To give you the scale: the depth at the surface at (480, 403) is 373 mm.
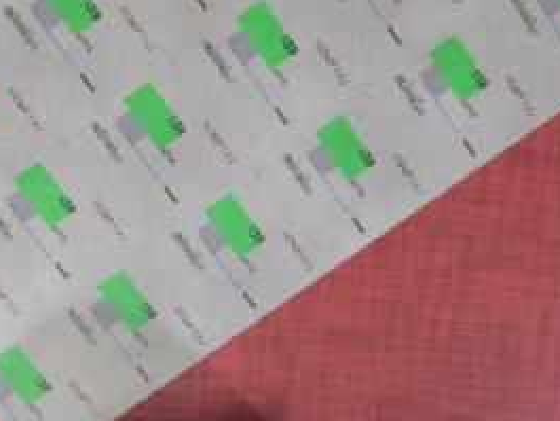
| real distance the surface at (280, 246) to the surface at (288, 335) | 38 mm |
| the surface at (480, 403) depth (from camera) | 373 mm |
